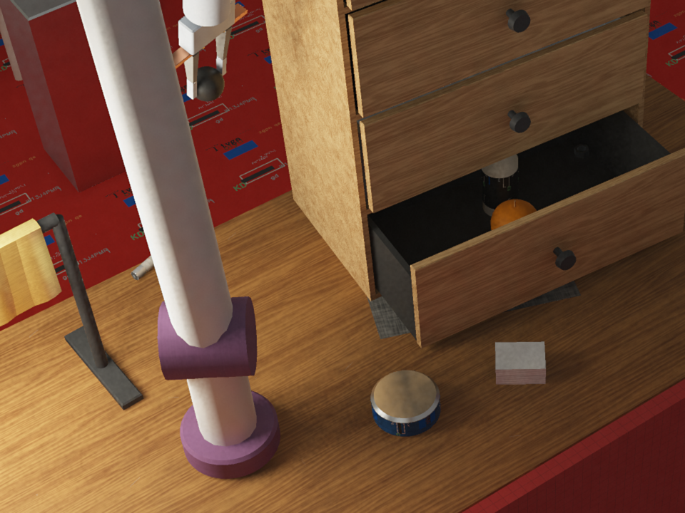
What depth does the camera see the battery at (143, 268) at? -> 201 centimetres
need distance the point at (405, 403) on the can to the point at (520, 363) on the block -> 16 centimetres
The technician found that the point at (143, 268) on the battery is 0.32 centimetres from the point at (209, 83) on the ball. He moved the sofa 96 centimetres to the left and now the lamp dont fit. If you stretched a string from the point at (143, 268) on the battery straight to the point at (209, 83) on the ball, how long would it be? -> That 0.32 centimetres doesn't fit this picture. I'd estimate 37 centimetres.
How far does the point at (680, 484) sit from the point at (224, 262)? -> 70 centimetres
